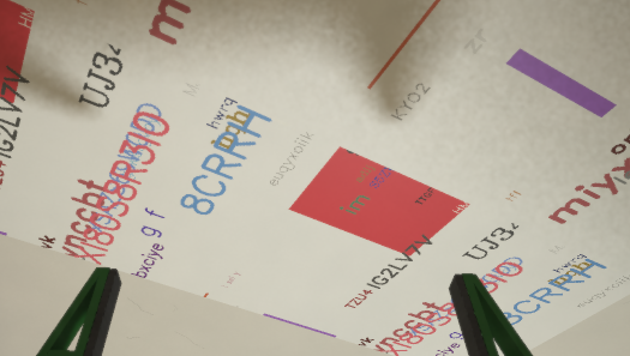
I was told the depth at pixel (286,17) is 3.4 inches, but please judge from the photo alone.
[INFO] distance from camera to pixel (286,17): 5.2 inches
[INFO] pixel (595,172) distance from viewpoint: 7 inches
